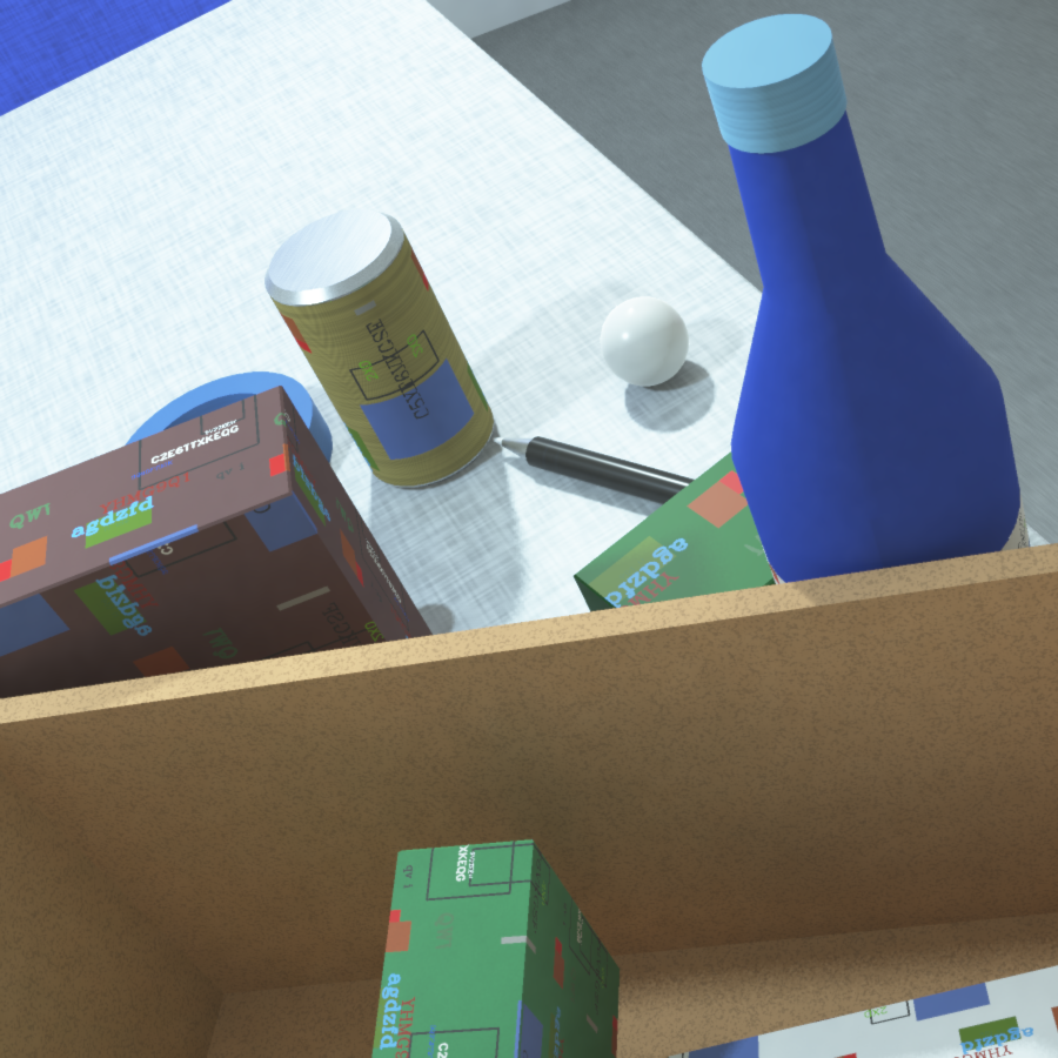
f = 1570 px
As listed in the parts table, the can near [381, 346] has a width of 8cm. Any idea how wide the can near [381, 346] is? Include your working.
Actual span = 8.0 cm (from the question)
No estimate is needed, so the answer is 8.0 cm.
